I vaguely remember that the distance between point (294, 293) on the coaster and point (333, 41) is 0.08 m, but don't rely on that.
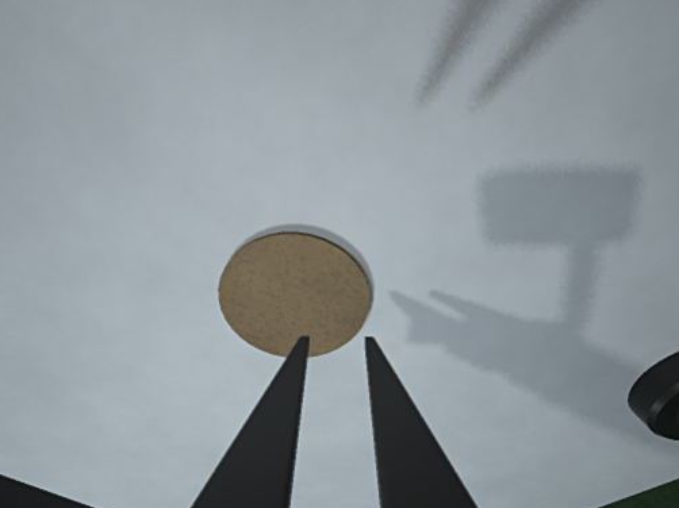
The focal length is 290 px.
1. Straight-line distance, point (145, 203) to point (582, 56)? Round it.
about 0.23 m
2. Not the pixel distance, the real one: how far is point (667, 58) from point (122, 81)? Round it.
about 0.25 m
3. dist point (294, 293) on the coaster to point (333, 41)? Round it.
about 0.13 m
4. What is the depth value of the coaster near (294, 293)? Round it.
about 0.18 m
